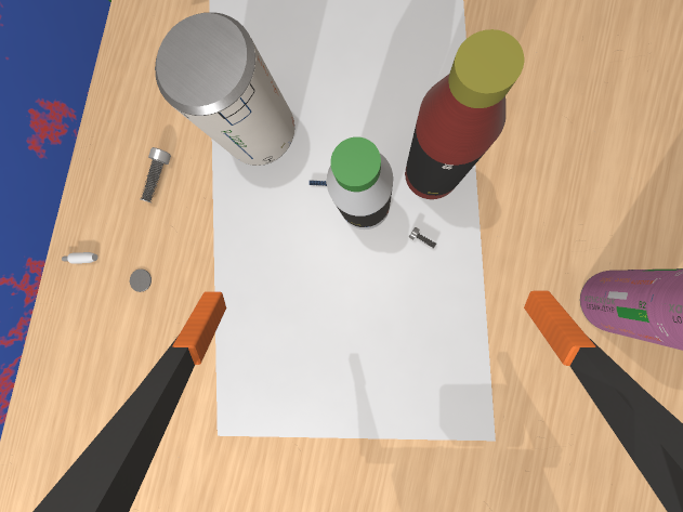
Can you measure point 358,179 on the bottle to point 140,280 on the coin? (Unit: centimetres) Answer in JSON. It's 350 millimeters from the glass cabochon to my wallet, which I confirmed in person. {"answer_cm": 27.1}
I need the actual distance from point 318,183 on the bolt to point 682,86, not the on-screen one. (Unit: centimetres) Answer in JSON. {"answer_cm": 33.2}
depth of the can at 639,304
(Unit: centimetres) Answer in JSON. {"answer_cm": 21.4}
